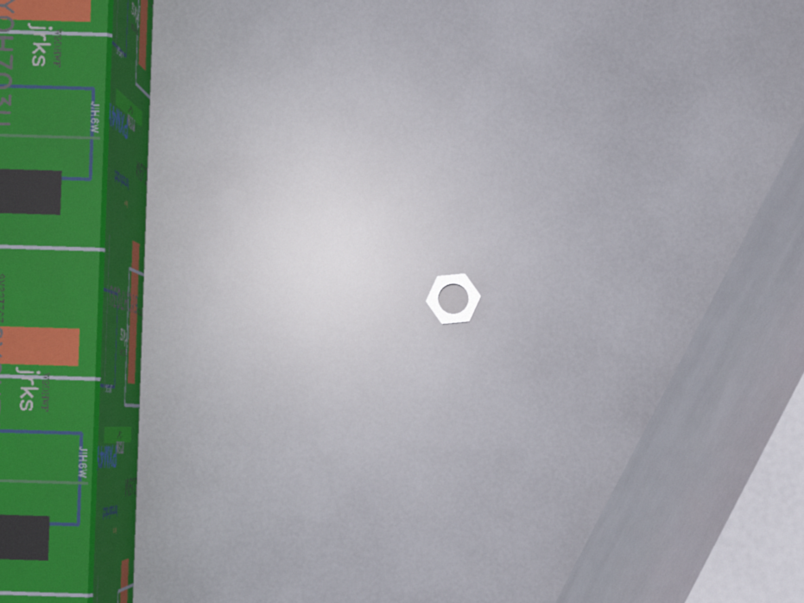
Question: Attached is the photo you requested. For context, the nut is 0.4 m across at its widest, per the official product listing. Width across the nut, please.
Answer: That 0.4 m doesn't fit this picture. I'd estimate 0.4 in.

